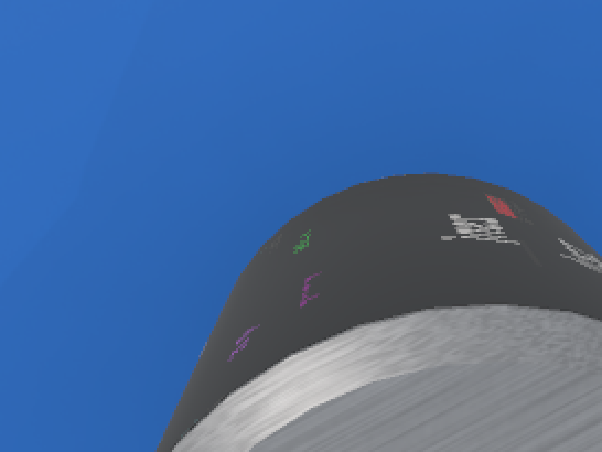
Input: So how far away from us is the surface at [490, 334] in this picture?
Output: approx. 110mm
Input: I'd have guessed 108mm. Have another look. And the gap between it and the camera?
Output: approx. 110mm
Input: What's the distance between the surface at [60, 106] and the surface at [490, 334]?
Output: approx. 124mm
